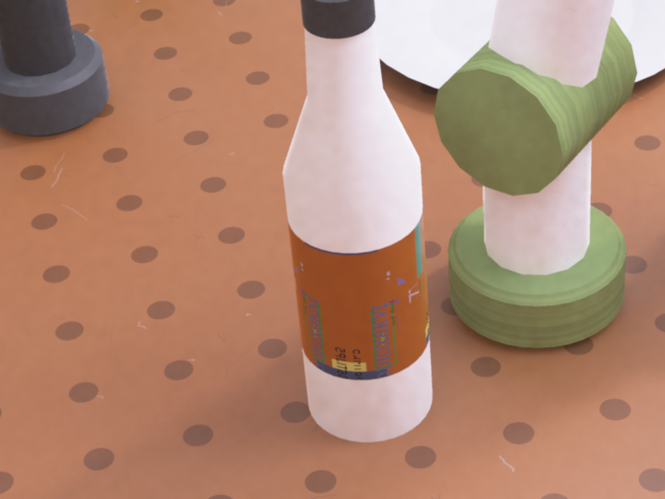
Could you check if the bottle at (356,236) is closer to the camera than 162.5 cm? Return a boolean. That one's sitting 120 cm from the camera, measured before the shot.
True
